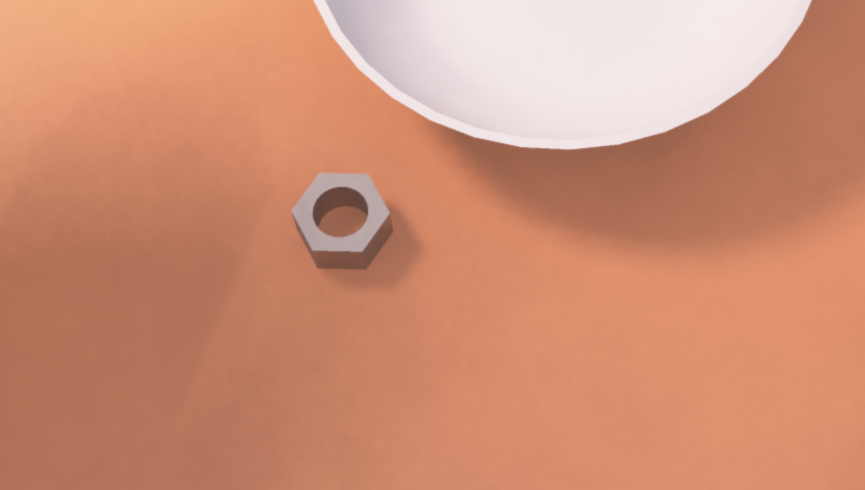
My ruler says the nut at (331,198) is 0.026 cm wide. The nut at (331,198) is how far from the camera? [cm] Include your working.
0.026 cm can't be right, so I'll go by the picture.
Physical size ≈ 2.6 cm
Edge pixels: (304, 241), (381, 200)
Apparent size = √((381 − 304)² + (241 − 200)²) = 87 px
Focal length ≈ 1830 px
Depth = focal length × physical size ÷ apparent size = 1830 × 2.6 ÷ 87 = 54.7 cm
